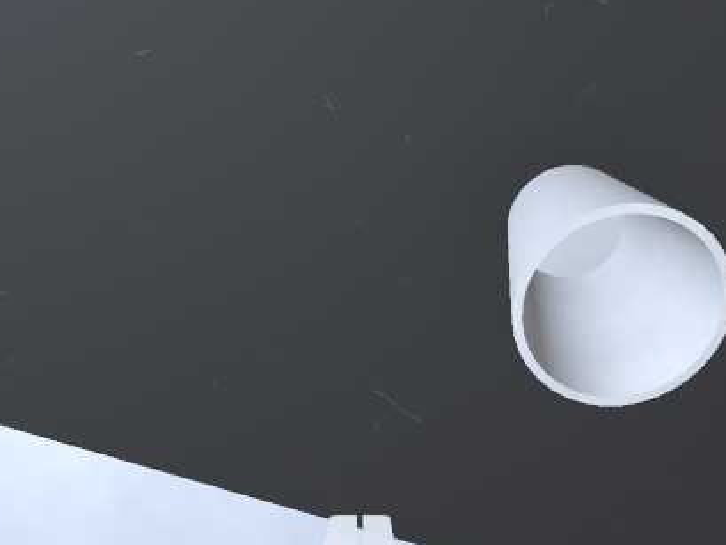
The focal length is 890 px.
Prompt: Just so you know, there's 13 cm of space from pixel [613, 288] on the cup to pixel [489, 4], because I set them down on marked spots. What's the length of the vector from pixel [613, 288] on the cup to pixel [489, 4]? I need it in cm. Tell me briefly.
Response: The answer is 13 cm.

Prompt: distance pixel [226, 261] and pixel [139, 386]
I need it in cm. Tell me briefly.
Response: 8 cm

